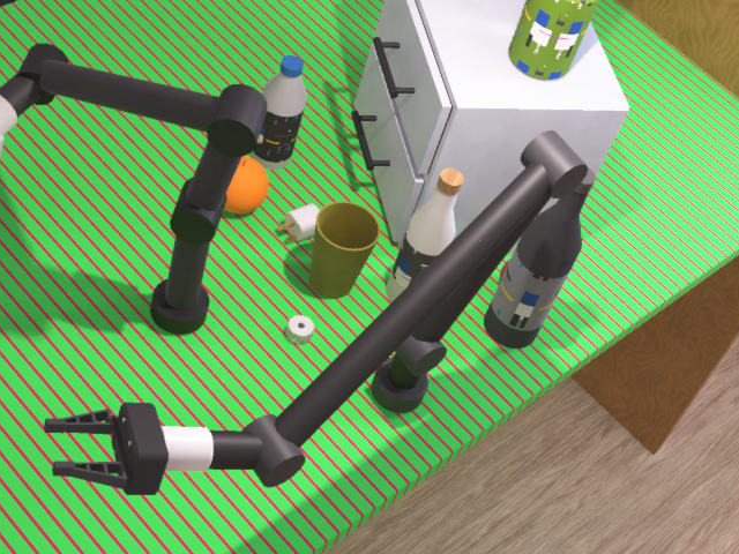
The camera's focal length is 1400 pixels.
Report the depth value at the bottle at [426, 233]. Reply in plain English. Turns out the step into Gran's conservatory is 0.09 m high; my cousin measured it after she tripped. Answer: Depth: 1.78 m.
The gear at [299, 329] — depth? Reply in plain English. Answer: Its depth is about 1.8 m.
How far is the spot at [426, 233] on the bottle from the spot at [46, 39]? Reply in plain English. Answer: The distance is about 0.68 m.
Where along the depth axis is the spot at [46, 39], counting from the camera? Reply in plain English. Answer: About 2.06 m.
